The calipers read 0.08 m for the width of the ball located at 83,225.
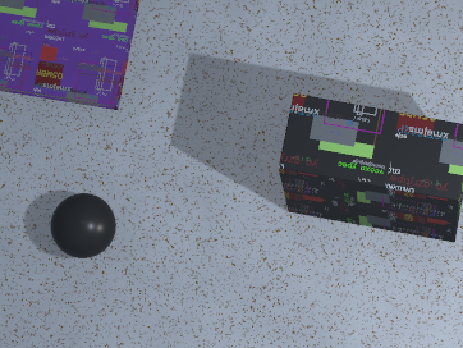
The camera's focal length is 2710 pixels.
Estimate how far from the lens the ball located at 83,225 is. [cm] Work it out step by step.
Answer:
True size ≈ 8.0 cm (as stated)
Opposite edges: (60, 248), (105, 203)
Size in the image = sqrt((105 - 60)^2 + (248 - 203)^2) = 64 px
Distance from the camera = focal length * true size / size in the image = 2710 * 8.0 / 64 = 338.8 cm
